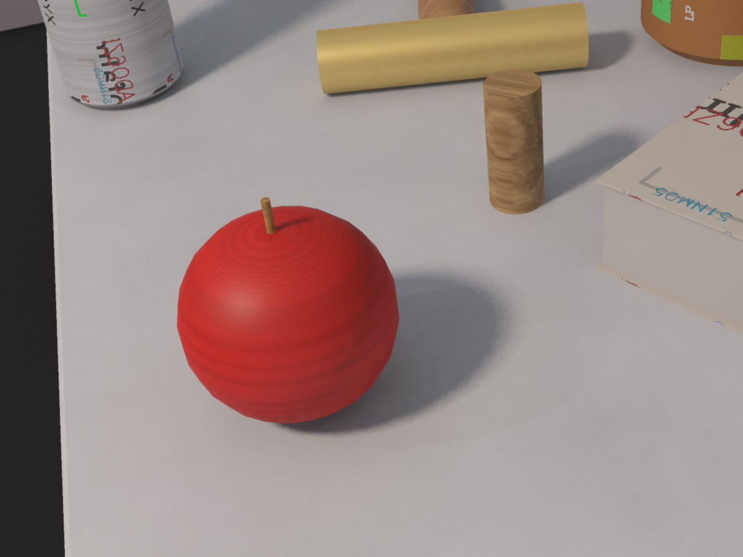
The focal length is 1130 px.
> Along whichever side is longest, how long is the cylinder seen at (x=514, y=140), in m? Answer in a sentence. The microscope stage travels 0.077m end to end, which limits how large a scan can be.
I make the cylinder seen at (x=514, y=140) about 0.05m.
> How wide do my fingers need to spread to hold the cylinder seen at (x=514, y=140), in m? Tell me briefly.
Maybe 0.019m.
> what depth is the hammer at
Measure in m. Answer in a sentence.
The camera is 0.458m from the hammer.
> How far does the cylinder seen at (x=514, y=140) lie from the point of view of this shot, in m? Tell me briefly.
Somewhere near 0.376m.
